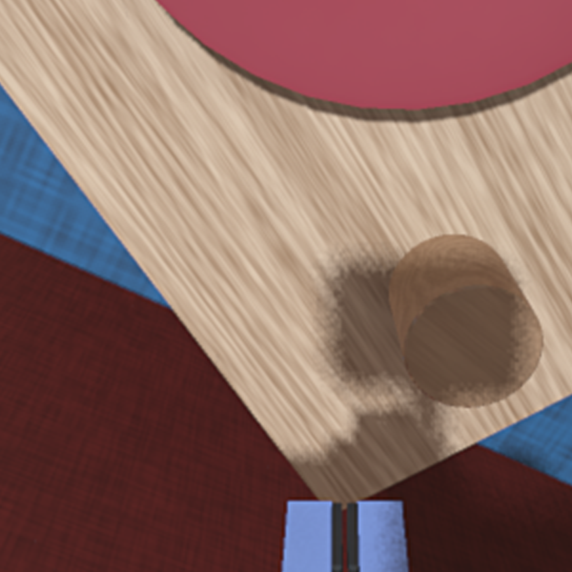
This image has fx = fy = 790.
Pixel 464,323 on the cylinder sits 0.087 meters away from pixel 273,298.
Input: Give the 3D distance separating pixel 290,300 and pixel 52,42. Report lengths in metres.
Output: The 3D distance between pixel 290,300 and pixel 52,42 comes to 0.139 meters.
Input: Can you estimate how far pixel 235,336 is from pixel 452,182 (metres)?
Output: The segment joining pixel 452,182 and pixel 235,336 has a length of 0.114 meters.
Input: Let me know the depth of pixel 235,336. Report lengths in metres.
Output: Seen from the camera, pixel 235,336 lies at a depth of 0.344 meters.
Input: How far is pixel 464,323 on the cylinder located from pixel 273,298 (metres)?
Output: A straight line from pixel 464,323 on the cylinder to pixel 273,298 would be 0.087 meters long.
